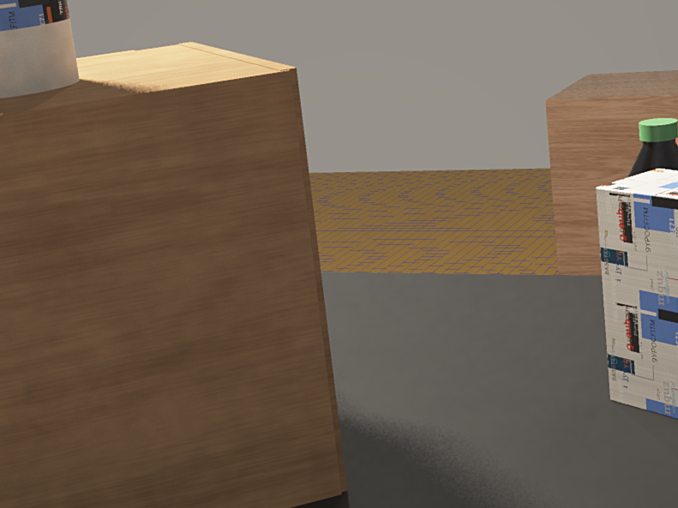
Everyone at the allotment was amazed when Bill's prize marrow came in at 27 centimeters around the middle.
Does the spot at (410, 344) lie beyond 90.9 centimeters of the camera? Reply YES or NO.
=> YES.
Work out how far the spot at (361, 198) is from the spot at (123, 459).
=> Roughly 492.2 centimeters.
